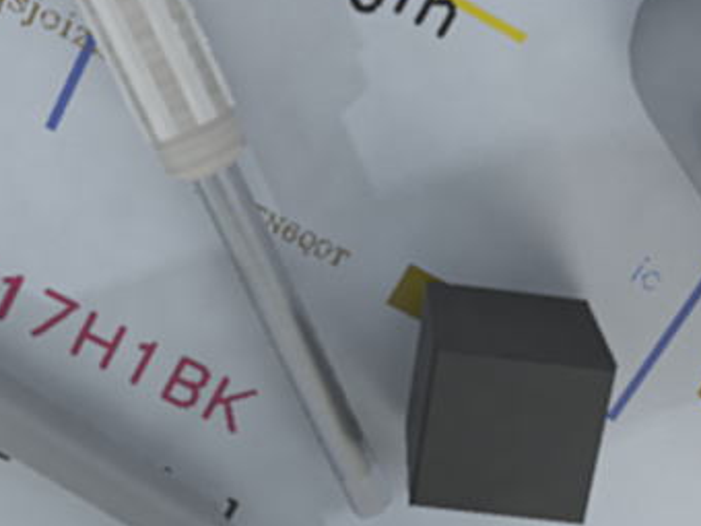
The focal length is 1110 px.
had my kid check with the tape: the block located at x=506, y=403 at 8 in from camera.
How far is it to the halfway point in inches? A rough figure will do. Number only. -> 4
